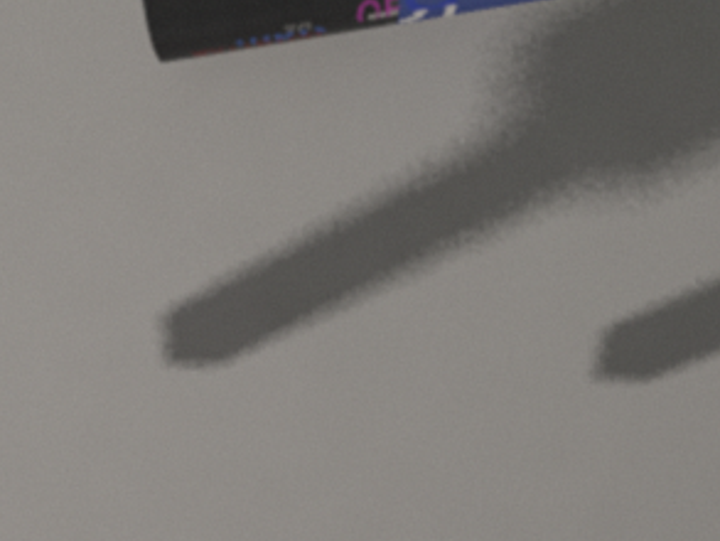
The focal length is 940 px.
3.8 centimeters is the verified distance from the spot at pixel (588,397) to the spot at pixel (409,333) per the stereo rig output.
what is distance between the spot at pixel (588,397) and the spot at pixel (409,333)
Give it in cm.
3.8

